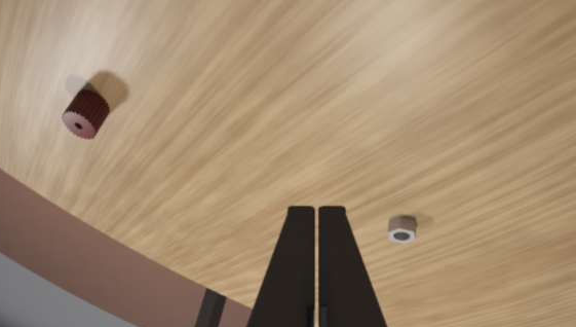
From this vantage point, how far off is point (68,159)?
0.366 meters.
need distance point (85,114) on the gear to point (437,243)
0.274 meters.
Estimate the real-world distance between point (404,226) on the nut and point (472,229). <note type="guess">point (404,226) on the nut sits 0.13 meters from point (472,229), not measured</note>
0.054 meters.
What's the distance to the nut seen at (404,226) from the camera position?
0.315 meters.
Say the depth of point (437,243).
0.339 meters.
